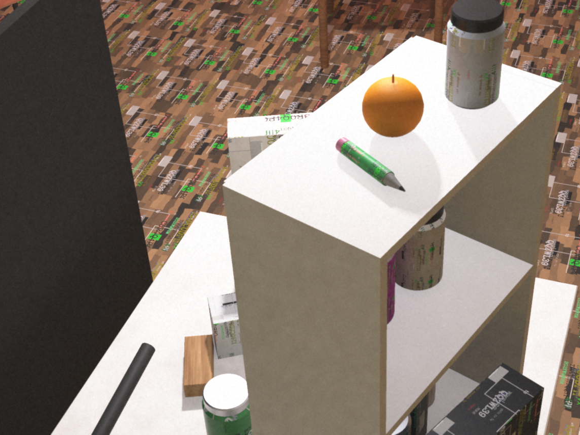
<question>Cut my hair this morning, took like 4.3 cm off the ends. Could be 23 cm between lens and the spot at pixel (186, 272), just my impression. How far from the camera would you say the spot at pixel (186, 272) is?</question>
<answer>Around 176.6 cm.</answer>
